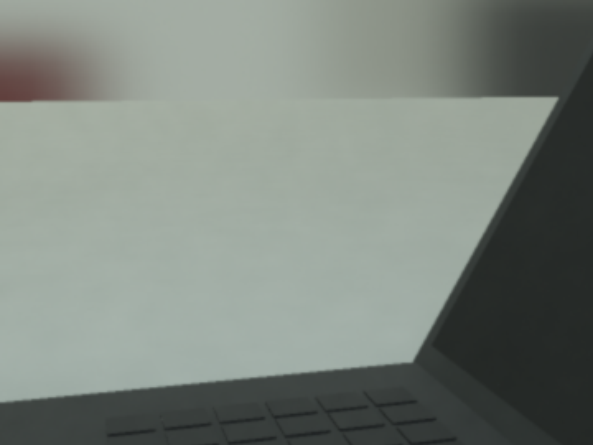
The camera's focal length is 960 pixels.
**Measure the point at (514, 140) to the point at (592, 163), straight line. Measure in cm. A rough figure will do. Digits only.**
145

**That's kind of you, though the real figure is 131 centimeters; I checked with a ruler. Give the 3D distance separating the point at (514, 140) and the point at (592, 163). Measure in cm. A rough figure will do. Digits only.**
131

